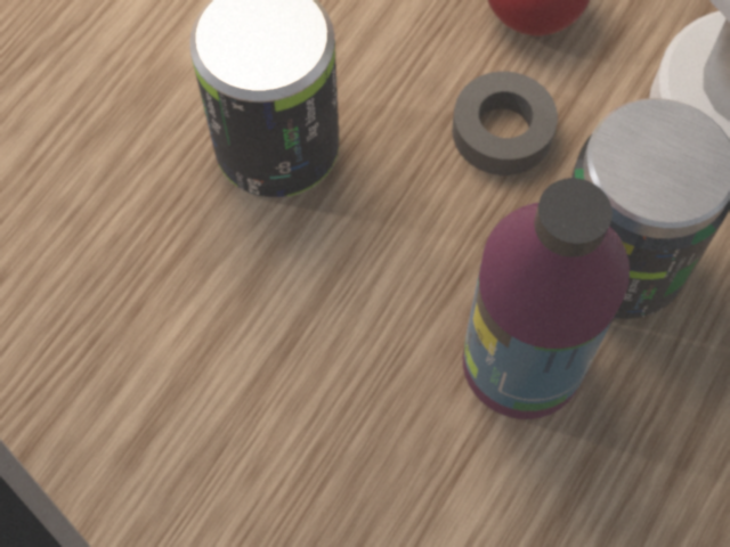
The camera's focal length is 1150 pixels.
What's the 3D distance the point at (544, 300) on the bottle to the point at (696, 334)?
17.7 cm
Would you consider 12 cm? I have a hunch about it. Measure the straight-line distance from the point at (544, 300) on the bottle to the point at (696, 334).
17.7 cm
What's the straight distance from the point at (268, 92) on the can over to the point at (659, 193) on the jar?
19.6 cm
